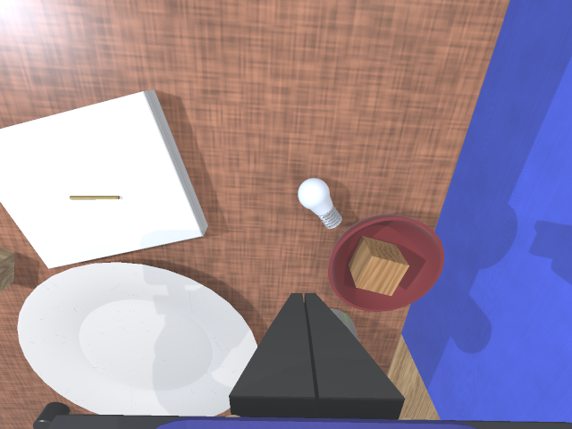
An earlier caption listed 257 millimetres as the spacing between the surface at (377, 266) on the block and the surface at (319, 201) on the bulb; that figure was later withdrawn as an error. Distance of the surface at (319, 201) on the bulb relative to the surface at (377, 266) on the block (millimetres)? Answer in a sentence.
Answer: The surface at (377, 266) on the block and the surface at (319, 201) on the bulb are 77 millimetres apart.
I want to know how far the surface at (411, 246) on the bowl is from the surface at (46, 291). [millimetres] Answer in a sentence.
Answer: From the surface at (411, 246) on the bowl to the surface at (46, 291) it is 366 millimetres.
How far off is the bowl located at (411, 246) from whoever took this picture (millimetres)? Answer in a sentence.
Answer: In camera coordinates, the bowl located at (411, 246) has a depth of 283 millimetres.
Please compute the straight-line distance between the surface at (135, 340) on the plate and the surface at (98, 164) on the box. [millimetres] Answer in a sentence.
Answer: A straight line from the surface at (135, 340) on the plate to the surface at (98, 164) on the box would be 218 millimetres long.
